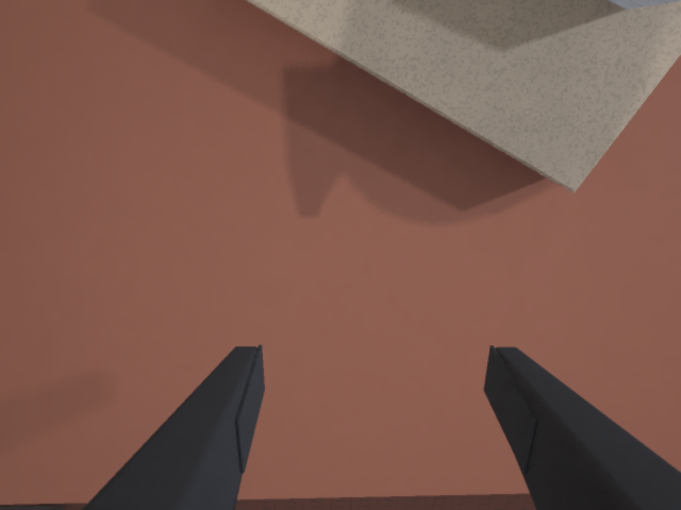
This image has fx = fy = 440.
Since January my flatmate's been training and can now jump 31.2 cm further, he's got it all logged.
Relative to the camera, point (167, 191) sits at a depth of 17.5 cm.
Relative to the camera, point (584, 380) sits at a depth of 22.2 cm.
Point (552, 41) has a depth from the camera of 13.7 cm.
